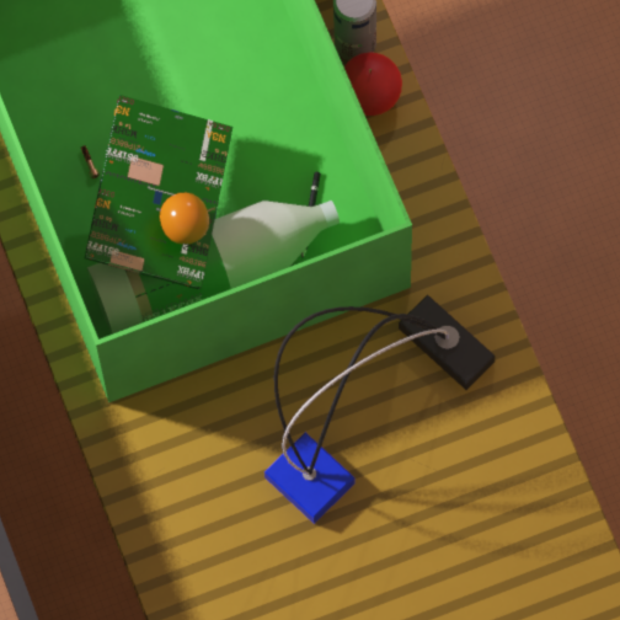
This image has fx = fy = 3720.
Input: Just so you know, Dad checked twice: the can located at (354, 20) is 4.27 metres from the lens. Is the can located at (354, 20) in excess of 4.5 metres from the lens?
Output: nope
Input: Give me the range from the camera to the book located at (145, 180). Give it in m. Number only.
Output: 4.22
